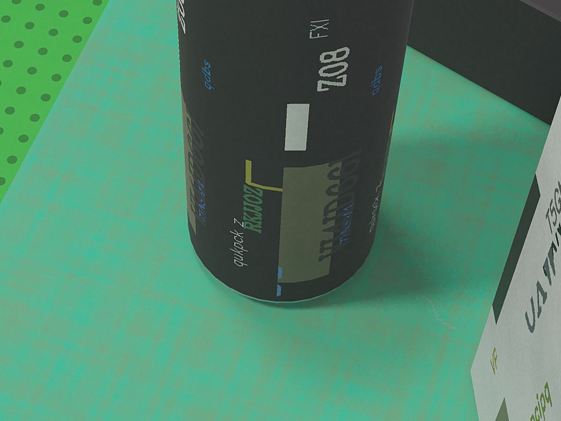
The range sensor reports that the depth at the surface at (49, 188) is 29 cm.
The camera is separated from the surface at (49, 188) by 29 cm.
